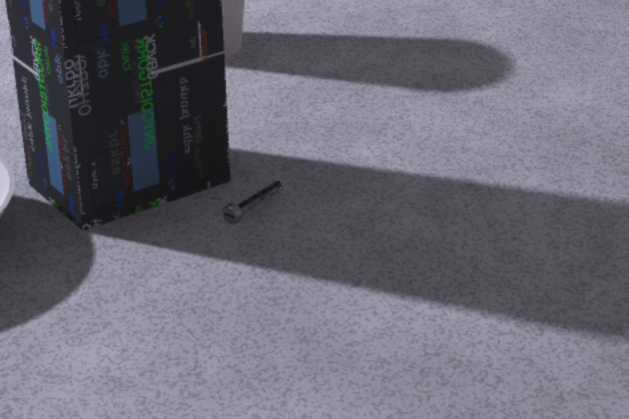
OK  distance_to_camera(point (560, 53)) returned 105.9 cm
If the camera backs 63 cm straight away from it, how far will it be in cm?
168.9 cm
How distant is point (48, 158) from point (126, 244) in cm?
7.1 cm
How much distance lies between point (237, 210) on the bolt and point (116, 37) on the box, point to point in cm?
11.7 cm
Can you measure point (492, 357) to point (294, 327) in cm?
9.9 cm
